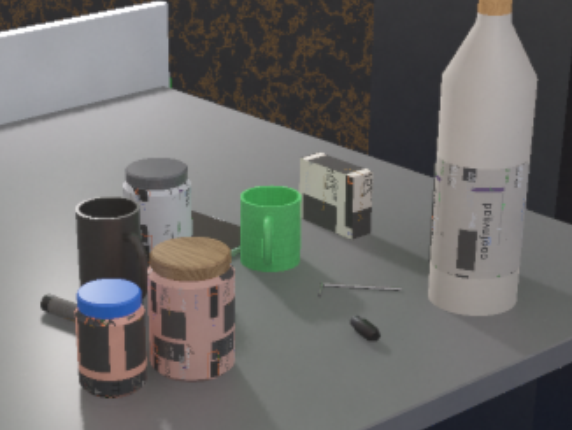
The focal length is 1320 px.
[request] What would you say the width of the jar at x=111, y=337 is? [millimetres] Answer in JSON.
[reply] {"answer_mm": 61}
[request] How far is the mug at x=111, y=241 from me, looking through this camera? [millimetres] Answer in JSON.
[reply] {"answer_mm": 1320}
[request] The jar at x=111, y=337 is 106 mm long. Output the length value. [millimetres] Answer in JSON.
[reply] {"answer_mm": 106}
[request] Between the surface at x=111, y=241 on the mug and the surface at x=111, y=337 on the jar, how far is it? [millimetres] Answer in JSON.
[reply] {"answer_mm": 174}
